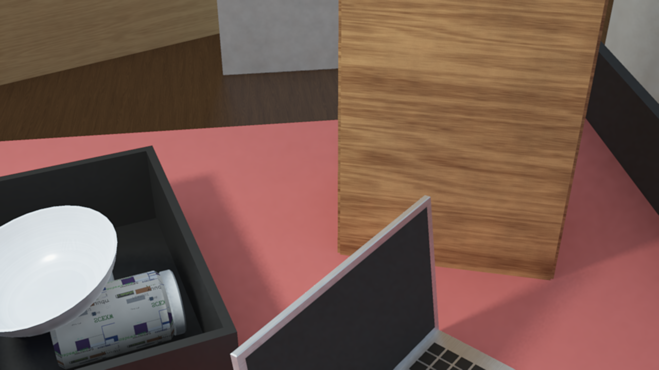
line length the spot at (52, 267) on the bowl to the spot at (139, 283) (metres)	0.107
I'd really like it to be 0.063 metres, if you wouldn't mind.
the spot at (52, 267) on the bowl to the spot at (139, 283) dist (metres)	0.107
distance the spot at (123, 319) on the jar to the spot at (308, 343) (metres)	0.258
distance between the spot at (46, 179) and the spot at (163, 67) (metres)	2.387
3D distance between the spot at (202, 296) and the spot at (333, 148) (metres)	0.489
